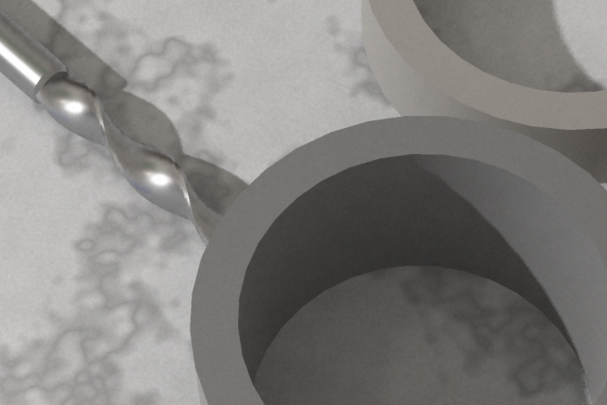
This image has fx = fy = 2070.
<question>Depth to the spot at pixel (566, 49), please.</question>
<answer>~19.9 in</answer>
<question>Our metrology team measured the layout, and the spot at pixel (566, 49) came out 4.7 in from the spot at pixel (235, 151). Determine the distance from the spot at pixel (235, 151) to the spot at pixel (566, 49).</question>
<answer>4.7 in</answer>
